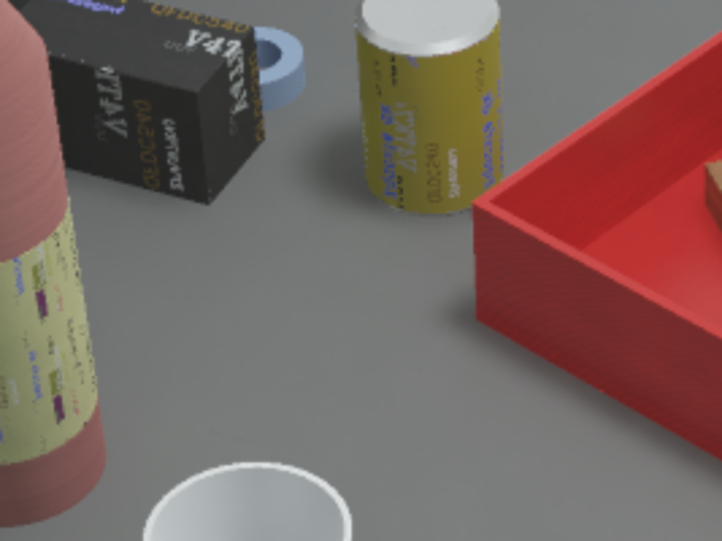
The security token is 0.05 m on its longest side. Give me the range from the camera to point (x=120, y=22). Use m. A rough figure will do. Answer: About 1.6 m
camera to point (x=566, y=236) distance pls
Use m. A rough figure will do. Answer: About 1.5 m
